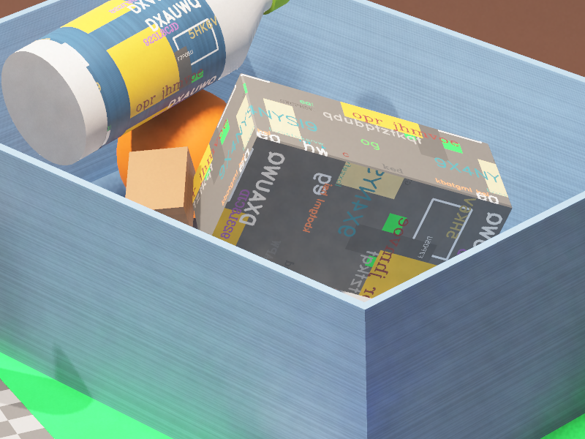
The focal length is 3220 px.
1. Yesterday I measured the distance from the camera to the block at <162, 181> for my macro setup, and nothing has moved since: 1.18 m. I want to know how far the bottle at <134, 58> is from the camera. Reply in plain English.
Depth: 1.21 m.
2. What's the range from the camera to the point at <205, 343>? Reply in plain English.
The camera is 1.11 m from the point at <205, 343>.
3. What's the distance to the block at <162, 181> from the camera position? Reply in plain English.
1.18 m.
